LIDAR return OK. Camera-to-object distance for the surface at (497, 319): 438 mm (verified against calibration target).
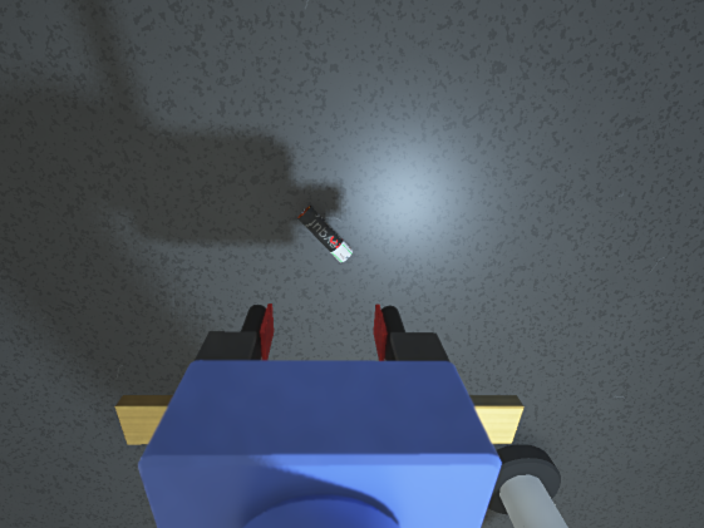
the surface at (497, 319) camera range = 438 mm
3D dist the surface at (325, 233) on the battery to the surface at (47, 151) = 281 mm
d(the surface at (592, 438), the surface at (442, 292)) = 344 mm
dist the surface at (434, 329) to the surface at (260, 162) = 278 mm
